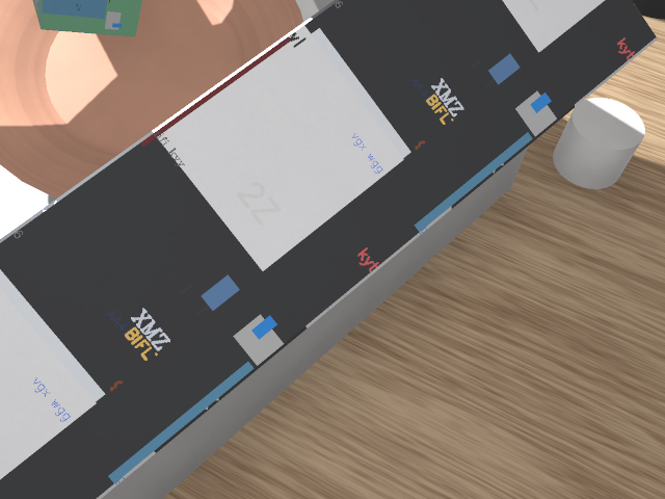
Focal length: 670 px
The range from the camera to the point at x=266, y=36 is 37.9 centimetres.
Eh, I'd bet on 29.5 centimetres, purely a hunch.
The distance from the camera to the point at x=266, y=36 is 37.9 centimetres.
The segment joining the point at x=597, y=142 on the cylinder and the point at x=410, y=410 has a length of 18.5 centimetres.
